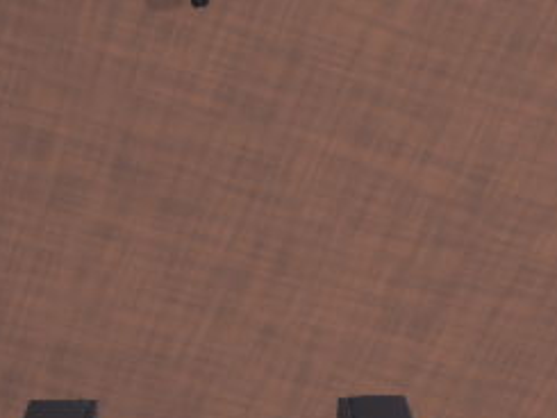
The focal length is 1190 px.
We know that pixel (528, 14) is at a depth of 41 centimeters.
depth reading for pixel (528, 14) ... 41 centimeters
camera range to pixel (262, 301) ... 45.9 centimeters
